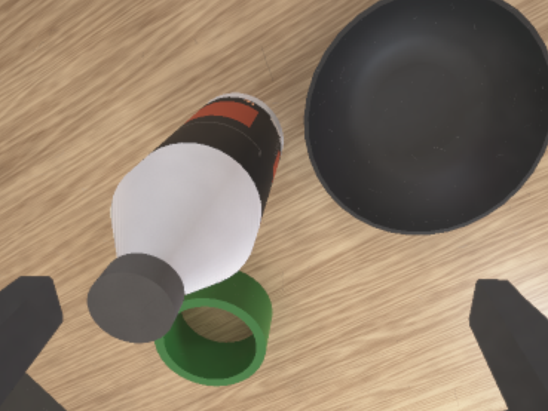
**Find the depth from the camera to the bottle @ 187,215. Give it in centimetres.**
19.2

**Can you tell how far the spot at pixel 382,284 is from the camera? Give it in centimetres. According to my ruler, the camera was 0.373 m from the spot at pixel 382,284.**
37.3

